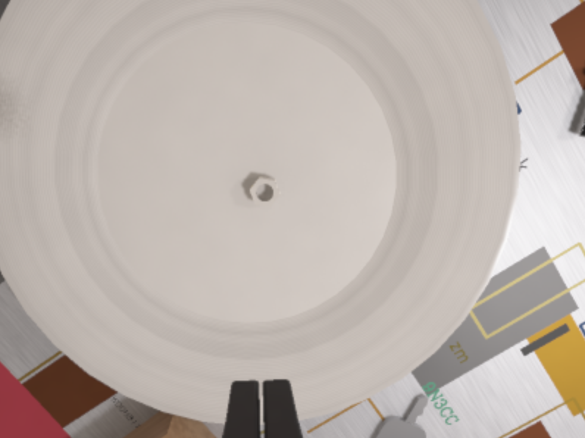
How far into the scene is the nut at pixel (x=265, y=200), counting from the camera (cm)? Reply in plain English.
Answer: Roughly 26.6 cm from the viewpoint.
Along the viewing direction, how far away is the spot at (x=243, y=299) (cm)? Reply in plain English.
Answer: It's 28.1 cm away.
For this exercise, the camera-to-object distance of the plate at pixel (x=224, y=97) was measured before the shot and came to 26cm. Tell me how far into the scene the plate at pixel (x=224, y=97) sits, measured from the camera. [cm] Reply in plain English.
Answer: Depth: 26 cm.
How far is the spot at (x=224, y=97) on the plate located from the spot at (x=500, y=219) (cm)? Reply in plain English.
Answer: I get 14.2 cm.
